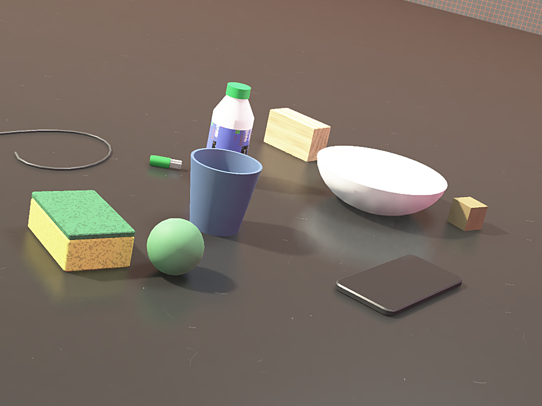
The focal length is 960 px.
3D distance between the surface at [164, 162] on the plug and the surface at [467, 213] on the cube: 401 mm
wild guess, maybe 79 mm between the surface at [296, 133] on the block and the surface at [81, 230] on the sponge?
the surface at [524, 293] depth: 1096 mm
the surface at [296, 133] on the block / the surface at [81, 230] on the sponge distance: 546 mm
